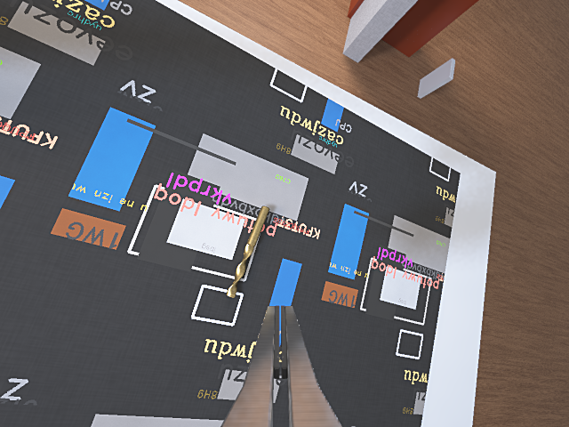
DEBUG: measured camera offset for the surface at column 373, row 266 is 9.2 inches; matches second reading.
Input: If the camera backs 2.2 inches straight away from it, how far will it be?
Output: 11.4 inches.
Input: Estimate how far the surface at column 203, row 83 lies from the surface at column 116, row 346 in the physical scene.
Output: Approx. 7.9 inches.
